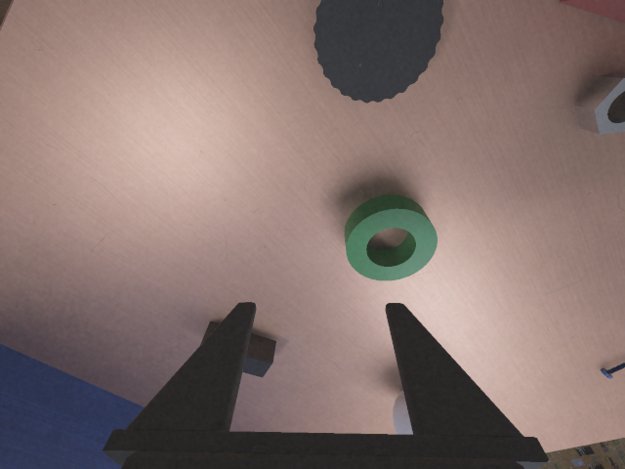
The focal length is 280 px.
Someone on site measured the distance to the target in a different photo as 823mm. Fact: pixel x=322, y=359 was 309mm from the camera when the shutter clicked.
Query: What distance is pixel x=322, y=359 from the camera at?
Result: 309mm
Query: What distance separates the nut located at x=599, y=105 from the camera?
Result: roughly 145mm
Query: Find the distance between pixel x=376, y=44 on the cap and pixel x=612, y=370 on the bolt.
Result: roughly 409mm
